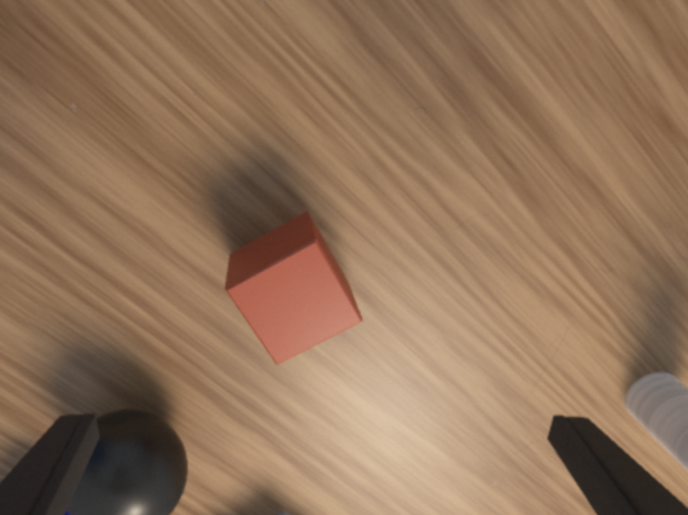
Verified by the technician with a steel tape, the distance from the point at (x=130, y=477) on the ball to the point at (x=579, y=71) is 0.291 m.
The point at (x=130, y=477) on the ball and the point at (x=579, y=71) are 0.291 m apart.
